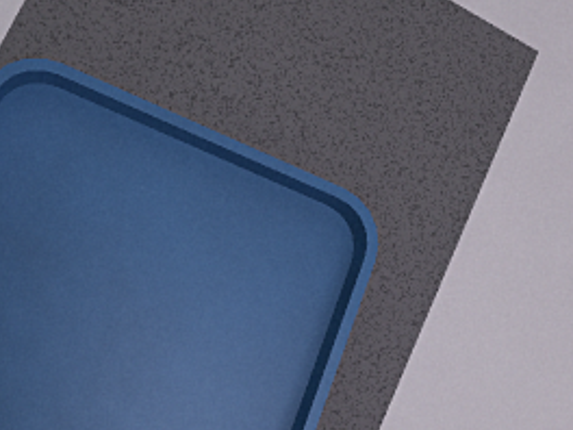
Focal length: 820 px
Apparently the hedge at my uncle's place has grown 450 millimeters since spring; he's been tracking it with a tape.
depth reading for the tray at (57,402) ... 377 millimeters.
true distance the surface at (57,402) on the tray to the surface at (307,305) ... 133 millimeters.
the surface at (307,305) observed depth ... 420 millimeters.
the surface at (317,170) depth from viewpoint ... 437 millimeters.
